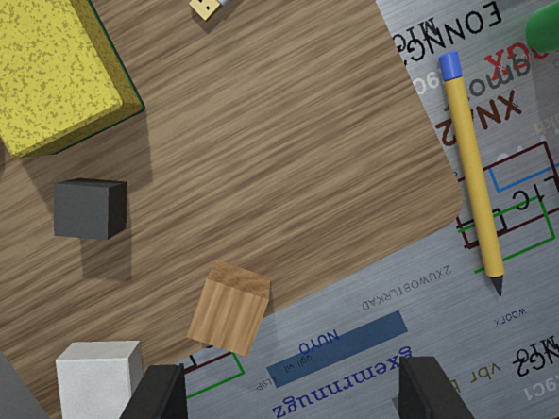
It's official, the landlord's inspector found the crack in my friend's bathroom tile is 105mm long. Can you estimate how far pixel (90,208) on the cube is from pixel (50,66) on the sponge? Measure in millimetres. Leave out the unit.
69
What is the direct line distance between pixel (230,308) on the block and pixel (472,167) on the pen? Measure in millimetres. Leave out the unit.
152
